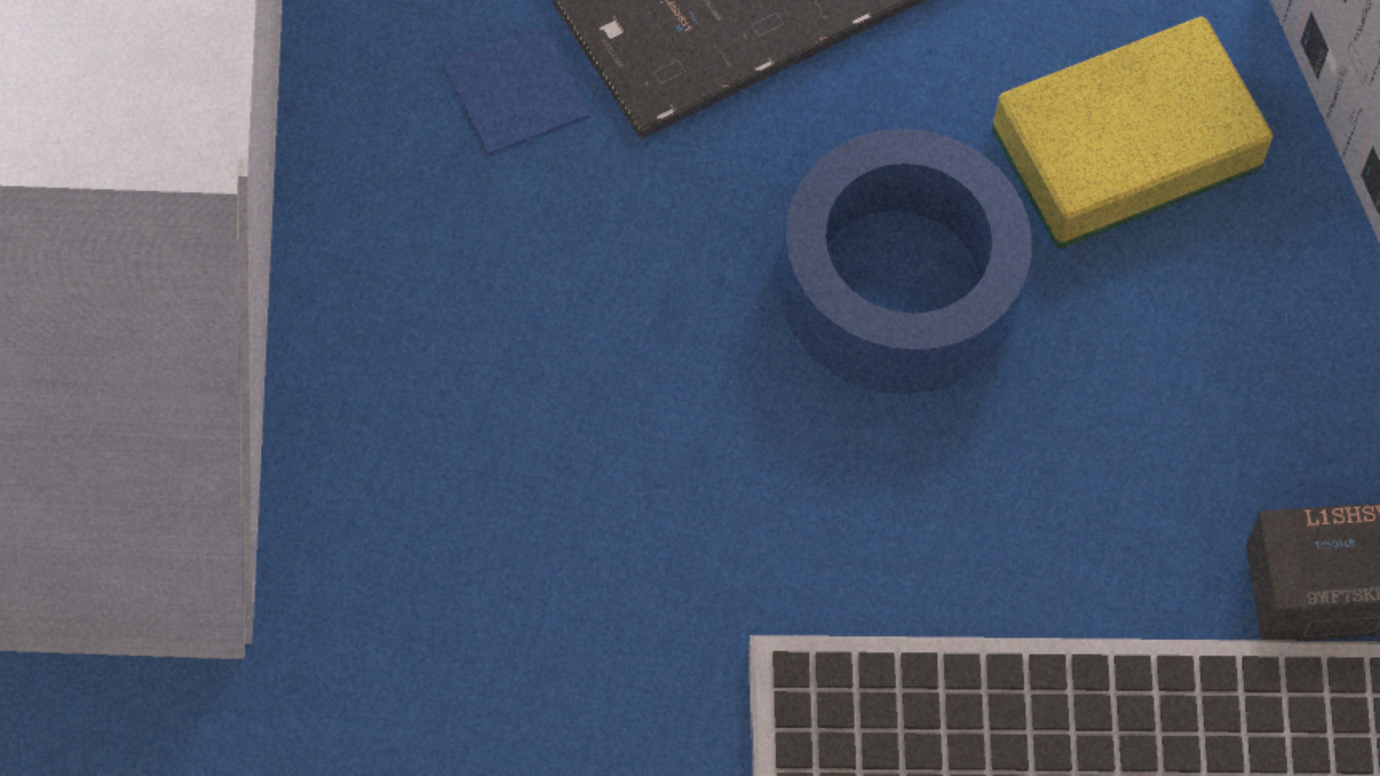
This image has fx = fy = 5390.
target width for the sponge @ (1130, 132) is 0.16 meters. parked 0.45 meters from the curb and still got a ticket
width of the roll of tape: 0.11 meters
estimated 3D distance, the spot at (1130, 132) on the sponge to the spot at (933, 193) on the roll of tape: 0.1 meters
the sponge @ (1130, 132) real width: 0.08 meters
